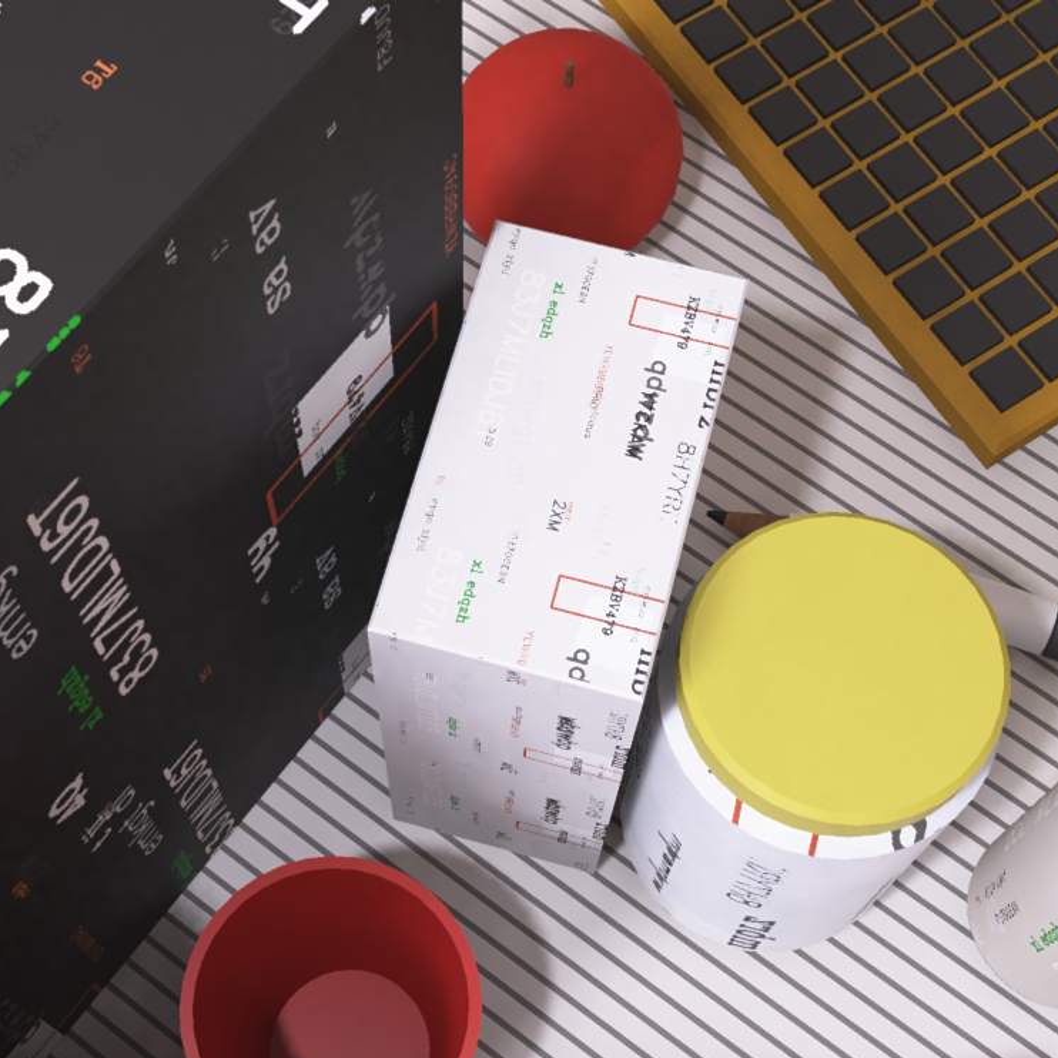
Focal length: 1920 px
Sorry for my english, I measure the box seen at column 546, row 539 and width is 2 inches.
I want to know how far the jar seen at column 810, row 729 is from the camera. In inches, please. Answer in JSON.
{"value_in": 14.1}
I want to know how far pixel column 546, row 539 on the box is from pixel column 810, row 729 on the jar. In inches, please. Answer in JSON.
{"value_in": 2.4}
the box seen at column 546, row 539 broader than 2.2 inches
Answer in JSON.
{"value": false}
